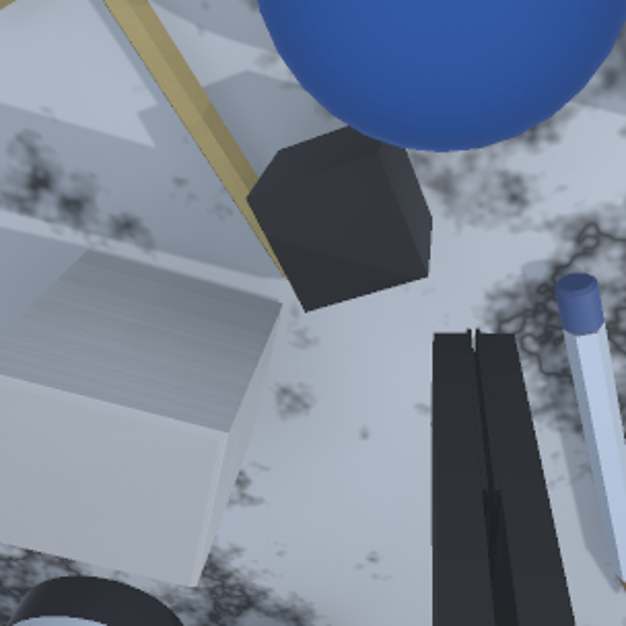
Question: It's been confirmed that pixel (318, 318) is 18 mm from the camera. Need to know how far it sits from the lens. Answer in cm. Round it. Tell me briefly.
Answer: Roughly 18 cm. The 18 mm figure must have the wrong number or unit.

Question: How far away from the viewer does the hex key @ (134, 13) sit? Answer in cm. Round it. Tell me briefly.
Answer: Somewhere near 13 cm.

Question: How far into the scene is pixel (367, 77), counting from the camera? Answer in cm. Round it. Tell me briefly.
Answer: I'd say 9 cm.

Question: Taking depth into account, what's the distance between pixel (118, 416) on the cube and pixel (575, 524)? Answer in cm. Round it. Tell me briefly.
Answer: Close to 14 cm.

